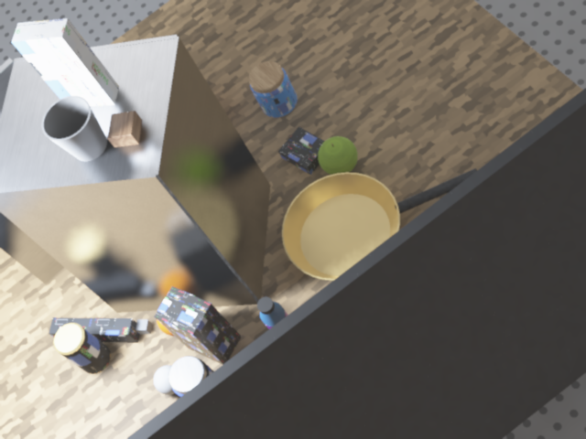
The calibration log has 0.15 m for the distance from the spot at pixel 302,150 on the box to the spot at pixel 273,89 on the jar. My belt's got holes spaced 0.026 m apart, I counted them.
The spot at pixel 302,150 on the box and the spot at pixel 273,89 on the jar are 0.15 m apart.
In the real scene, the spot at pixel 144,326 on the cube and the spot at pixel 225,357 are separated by 0.2 m, point to point.
